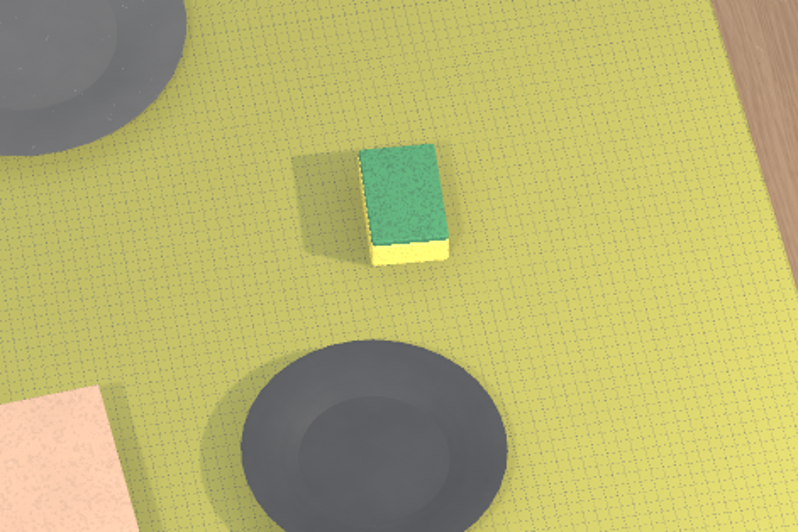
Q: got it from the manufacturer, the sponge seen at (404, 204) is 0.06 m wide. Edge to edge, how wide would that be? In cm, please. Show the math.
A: Physical size ≈ 6.0 cm (as stated)
Answer: 6.0 cm
